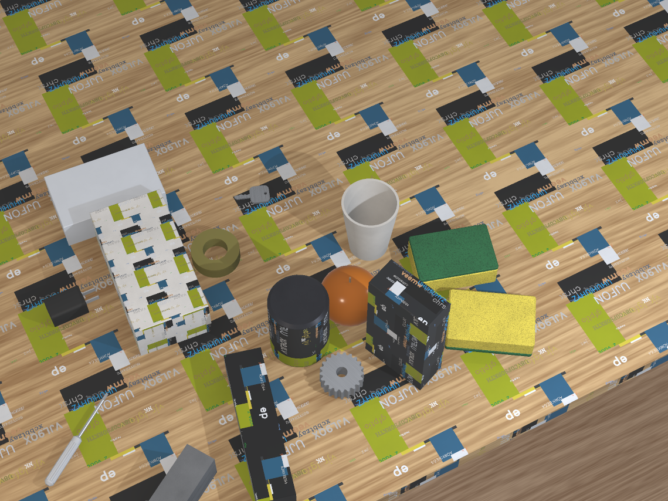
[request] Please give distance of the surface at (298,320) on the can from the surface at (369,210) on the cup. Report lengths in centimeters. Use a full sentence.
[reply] The distance from the surface at (298,320) on the can to the surface at (369,210) on the cup is 23 centimeters.
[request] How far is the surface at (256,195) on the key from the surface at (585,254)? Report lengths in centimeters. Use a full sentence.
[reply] The distance from the surface at (256,195) on the key to the surface at (585,254) is 44 centimeters.
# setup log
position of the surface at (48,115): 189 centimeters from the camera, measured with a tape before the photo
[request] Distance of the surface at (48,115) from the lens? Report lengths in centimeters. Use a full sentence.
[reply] The camera sees the surface at (48,115) at a depth of 189 centimeters.
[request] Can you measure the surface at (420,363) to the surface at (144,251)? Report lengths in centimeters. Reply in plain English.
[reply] Straight-line distance, the surface at (420,363) to the surface at (144,251): 37 centimeters.
